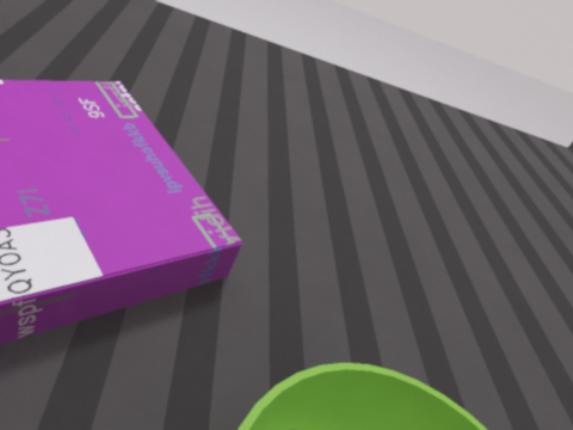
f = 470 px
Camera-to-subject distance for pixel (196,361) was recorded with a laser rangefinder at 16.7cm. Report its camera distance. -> 16.7cm
